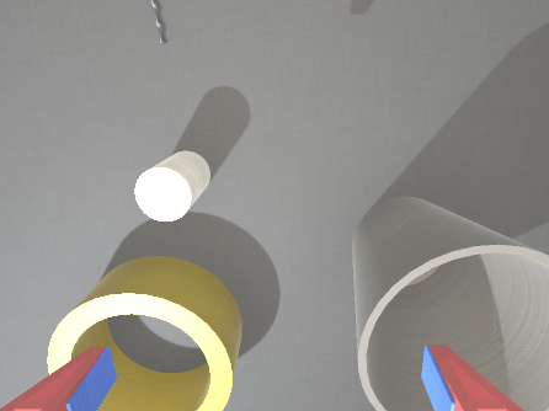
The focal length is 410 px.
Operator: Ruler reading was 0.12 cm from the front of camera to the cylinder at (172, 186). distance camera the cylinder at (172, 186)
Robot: 0.12 cm can't be right. It looks like about 19 cm.
